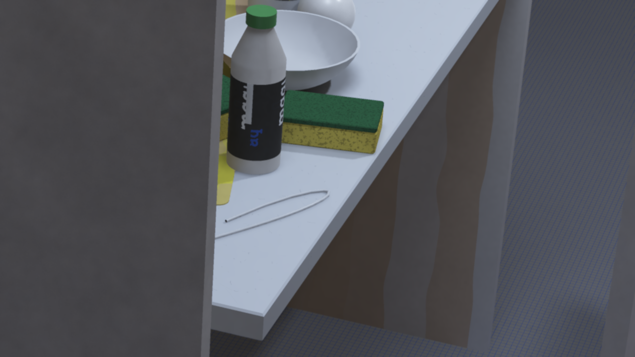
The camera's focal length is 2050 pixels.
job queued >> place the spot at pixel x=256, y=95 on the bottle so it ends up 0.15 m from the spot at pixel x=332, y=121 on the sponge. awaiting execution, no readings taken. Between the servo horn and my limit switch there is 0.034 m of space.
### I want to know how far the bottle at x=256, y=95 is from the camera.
2 m or so.

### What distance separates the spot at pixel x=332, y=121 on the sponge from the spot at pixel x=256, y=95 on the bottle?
Somewhere around 0.12 m.

